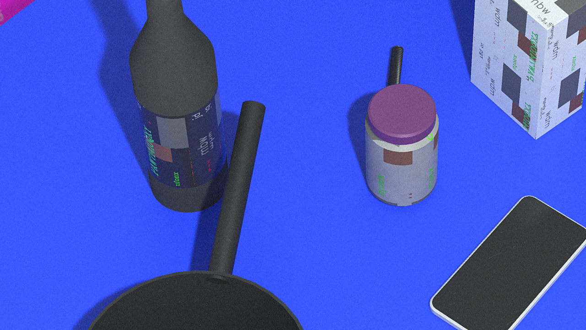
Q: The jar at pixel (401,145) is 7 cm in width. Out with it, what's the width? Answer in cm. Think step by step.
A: Physical size ≈ 7.0 cm (from the question)
So the width is 7.0 cm.
